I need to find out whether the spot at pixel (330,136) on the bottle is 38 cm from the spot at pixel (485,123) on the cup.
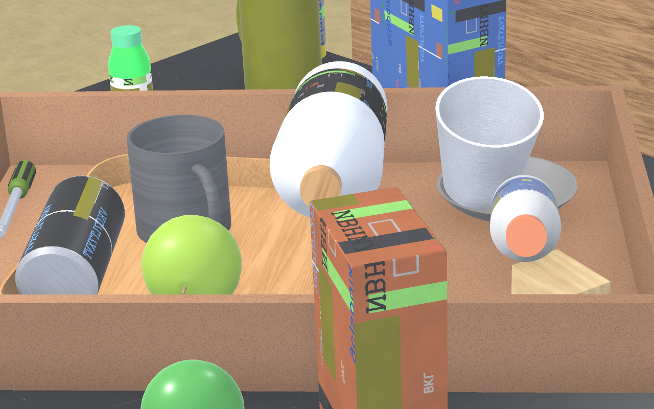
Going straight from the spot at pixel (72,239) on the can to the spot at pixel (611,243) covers 45.3 cm.
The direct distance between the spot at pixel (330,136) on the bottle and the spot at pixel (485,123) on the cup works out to 23.1 cm.
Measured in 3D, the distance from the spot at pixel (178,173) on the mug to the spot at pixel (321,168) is 21 cm.
